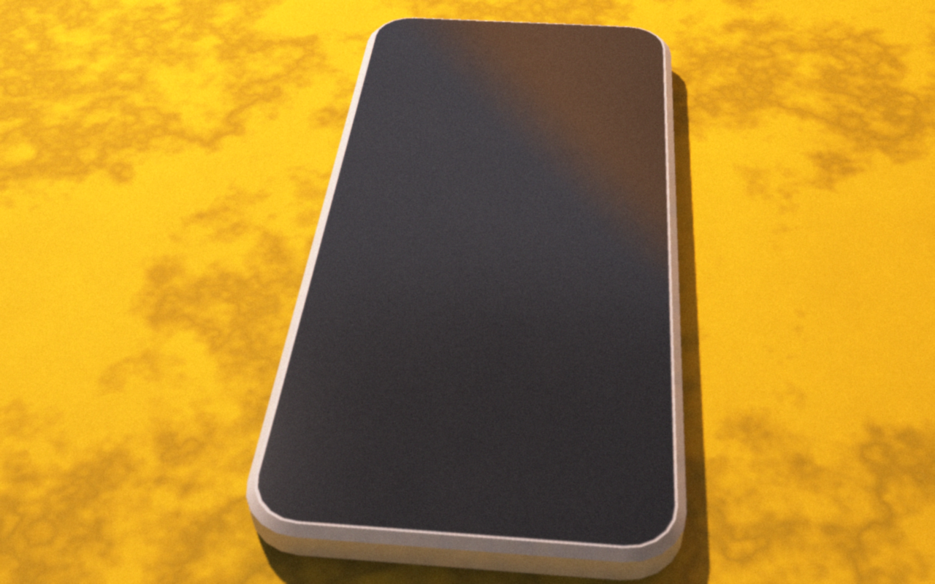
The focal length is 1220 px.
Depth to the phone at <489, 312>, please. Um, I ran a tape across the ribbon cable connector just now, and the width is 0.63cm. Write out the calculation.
Physical size: about 6.8 cm
Opposite edges: (303, 278), (679, 307)
Size in the image = sqrt((679 - 303)^2 + (307 - 278)^2) = 377 px
Distance = focal length * physical size / size in the image = 1220 * 6.8 / 377 = 22.0 cm
